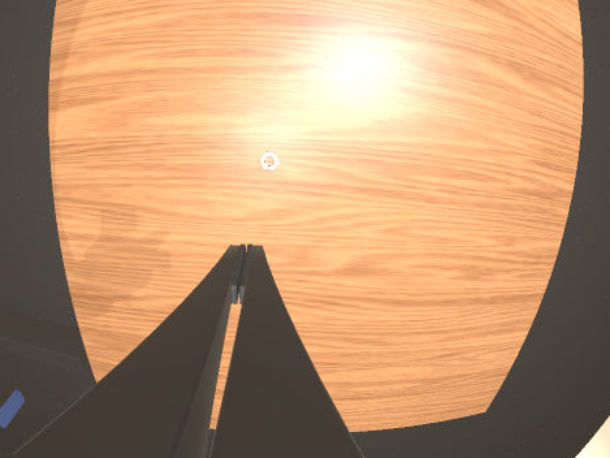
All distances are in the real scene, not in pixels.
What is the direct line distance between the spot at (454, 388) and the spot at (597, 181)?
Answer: 1.575 m
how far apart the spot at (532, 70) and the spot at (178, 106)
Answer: 0.51 m
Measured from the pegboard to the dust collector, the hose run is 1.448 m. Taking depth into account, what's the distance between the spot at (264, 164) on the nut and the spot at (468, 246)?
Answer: 0.319 m
